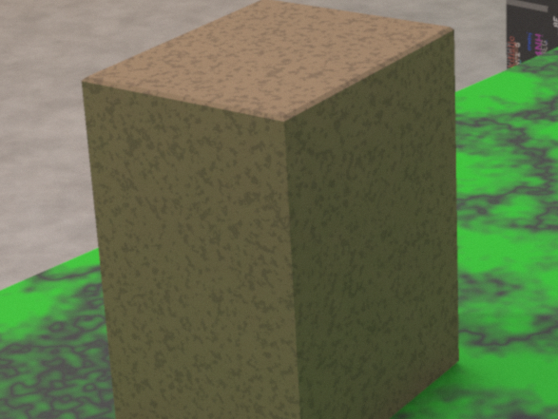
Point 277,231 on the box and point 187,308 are 3.6 centimeters apart.
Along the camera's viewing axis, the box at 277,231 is 35.4 centimeters out.
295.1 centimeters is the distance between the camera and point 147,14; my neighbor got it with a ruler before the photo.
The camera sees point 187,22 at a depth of 289.7 centimeters.
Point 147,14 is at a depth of 295.1 centimeters.
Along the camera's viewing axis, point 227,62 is 37.6 centimeters out.
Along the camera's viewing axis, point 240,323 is 37 centimeters out.
